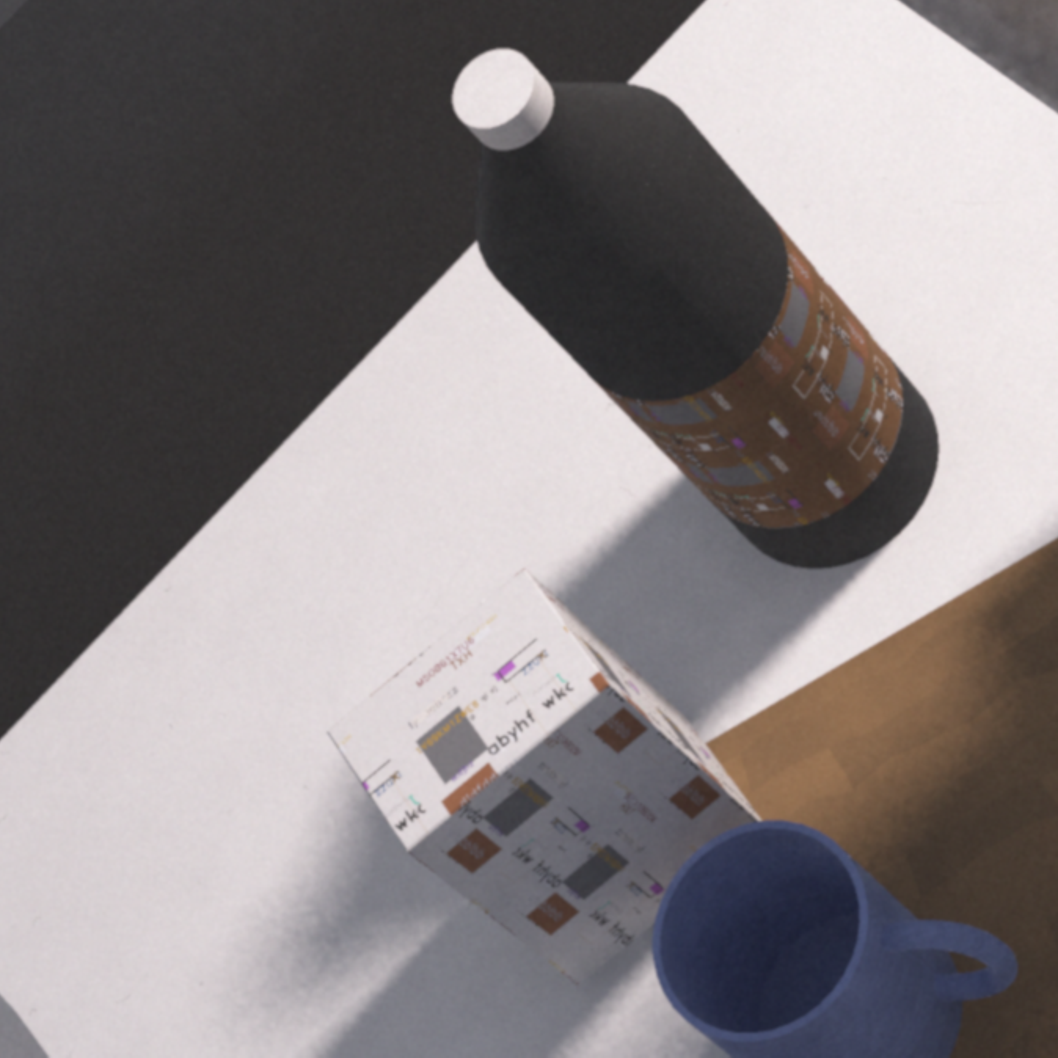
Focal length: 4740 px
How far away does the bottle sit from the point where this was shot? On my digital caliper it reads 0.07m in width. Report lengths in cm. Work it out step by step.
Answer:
True span ≈ 7.0 cm (given)
Opposite edges: (596, 382), (771, 216)
Span in pixels = √((771 − 596)² + (382 − 216)²) = 241 px
Distance = focal length × true span ÷ span in pixels = 4740 × 7.0 ÷ 241 = 137.7 cm
